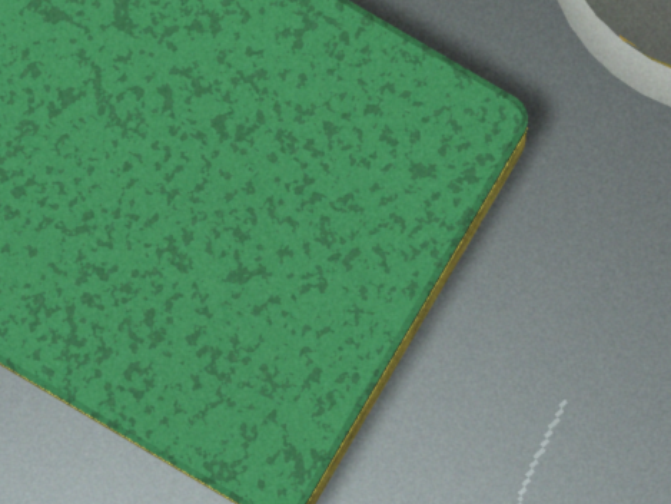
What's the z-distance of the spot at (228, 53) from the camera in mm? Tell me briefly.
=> The distance between the lens and the spot at (228, 53) is 715 millimeters.
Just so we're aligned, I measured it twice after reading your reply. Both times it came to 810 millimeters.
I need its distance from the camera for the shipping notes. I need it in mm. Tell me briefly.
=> The distance from the camera to the spot at (228, 53) is 810 millimeters.
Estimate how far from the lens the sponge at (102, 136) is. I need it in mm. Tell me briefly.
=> Seen from the camera, the sponge at (102, 136) lies at a depth of 809 millimeters.
